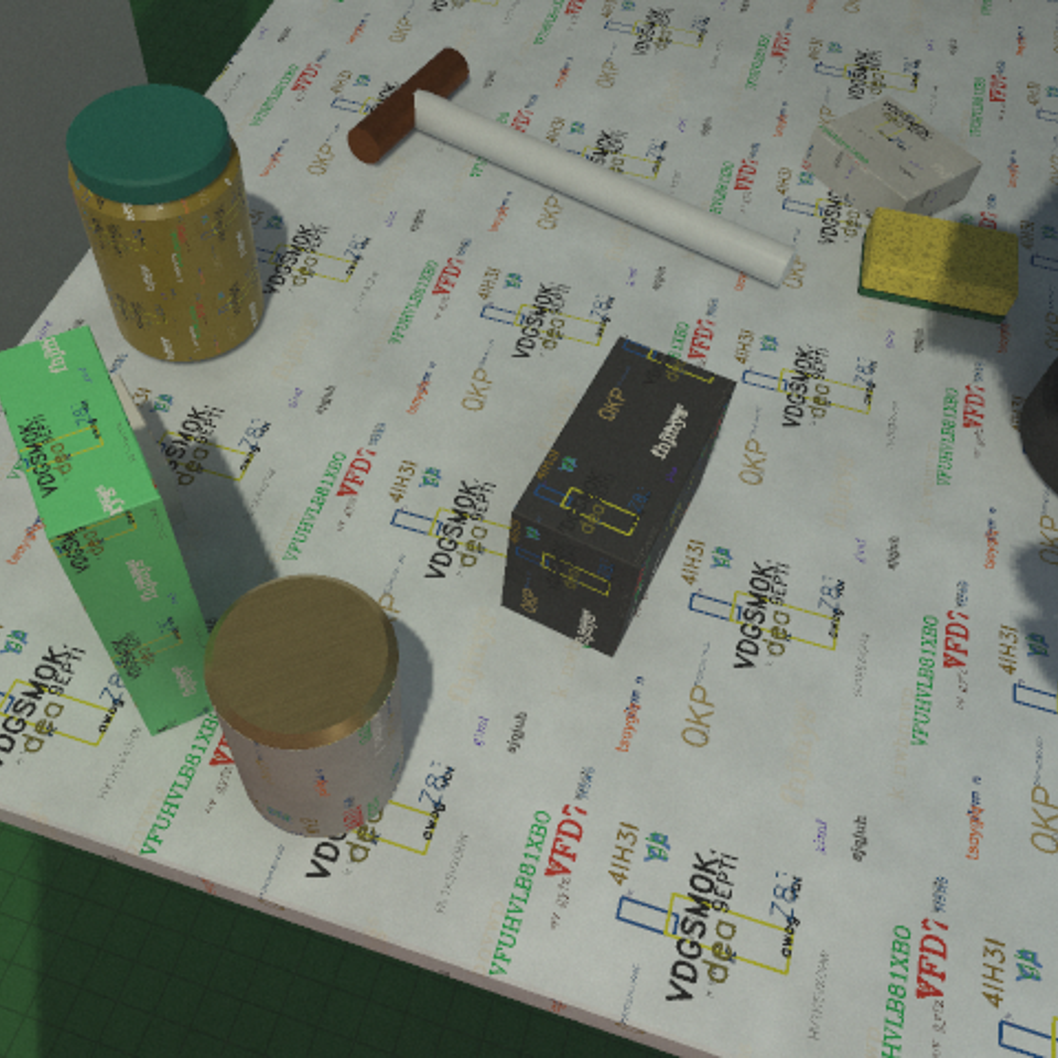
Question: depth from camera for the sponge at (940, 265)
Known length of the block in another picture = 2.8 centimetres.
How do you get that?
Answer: Actual size: about 9.1 cm
Edges: (862, 250), (1016, 280)
Size in the image = sqrt((1016 - 862)^2 + (280 - 250)^2) = 157 px
Focal length: about 1090 px
Distance = focal length * actual size / size in the image = 1090 * 9.1 / 157 = 63.2 cm
